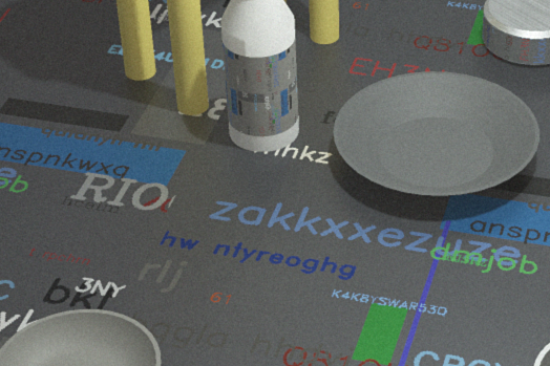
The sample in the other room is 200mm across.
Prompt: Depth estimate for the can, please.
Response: around 1312mm

